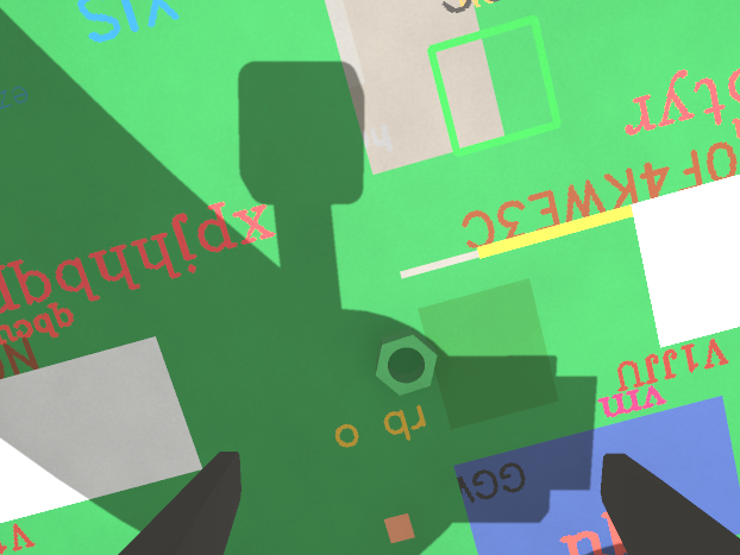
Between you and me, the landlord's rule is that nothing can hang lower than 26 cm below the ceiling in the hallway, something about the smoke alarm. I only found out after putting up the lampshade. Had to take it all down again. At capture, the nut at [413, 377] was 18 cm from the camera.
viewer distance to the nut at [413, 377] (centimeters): 18
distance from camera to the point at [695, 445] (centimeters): 19
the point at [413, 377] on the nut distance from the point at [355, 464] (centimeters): 3
